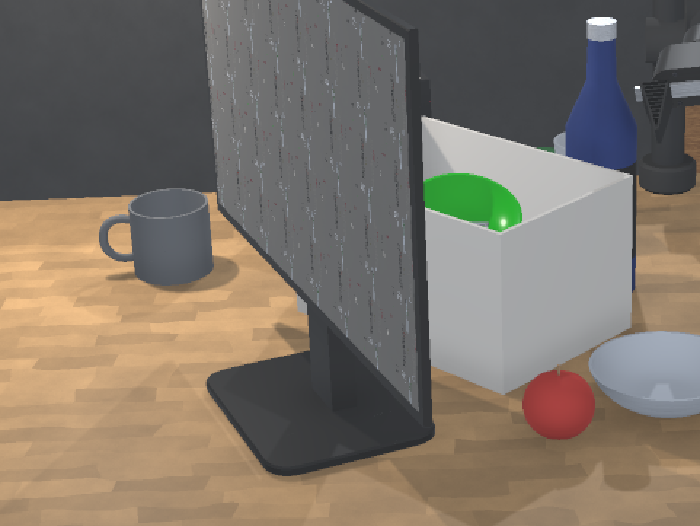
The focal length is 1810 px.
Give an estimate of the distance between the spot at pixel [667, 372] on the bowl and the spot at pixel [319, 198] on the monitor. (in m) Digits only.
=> 0.41
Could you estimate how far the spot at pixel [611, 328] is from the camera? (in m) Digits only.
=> 1.87
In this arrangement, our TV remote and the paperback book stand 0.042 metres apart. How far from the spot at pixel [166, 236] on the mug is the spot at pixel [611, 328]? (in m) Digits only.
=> 0.51
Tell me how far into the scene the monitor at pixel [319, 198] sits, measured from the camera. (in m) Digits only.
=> 1.61
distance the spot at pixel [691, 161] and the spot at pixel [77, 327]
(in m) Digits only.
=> 0.79
